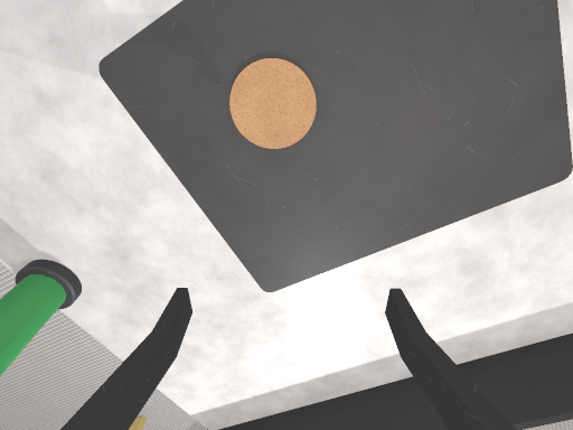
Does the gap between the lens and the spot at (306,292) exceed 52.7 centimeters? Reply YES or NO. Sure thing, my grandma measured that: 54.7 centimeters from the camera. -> YES
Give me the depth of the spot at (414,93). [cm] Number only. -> 37.8
